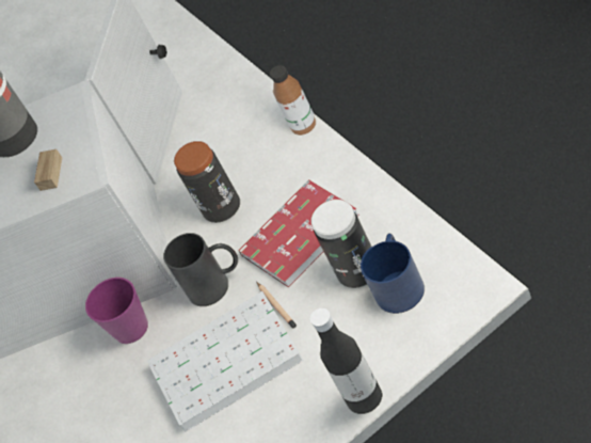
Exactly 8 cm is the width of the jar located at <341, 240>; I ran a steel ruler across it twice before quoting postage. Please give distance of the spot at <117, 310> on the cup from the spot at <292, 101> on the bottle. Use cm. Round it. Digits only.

53

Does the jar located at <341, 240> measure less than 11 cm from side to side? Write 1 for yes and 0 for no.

1

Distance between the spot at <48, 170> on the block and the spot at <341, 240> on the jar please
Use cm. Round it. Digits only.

54

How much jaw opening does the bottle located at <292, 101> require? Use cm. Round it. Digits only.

5

